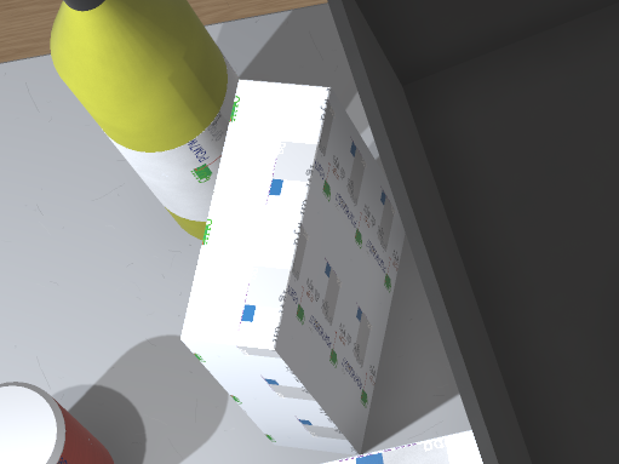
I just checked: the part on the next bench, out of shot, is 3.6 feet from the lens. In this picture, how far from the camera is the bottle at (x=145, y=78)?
5.7 feet or so.
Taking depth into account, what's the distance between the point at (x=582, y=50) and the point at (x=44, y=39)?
They're about 4.1 feet apart.
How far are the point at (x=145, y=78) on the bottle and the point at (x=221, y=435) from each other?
Straight line: 0.9 feet.
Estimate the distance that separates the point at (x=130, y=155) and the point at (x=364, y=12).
Somewhere around 0.6 feet.
